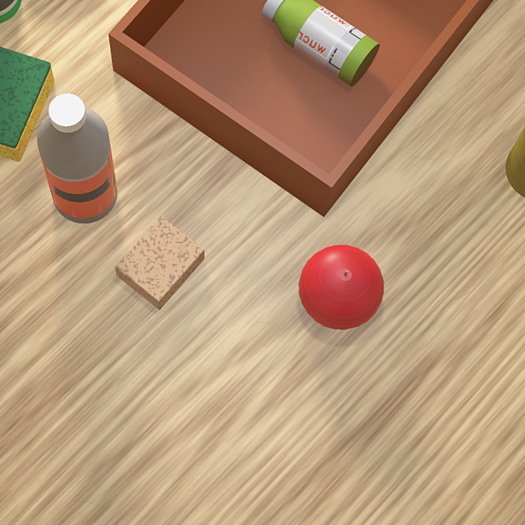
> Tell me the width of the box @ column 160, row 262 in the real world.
2.8 in
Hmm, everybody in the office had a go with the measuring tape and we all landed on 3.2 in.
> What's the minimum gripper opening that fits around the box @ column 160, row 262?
3.2 in
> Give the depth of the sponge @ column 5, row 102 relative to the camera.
56.6 in
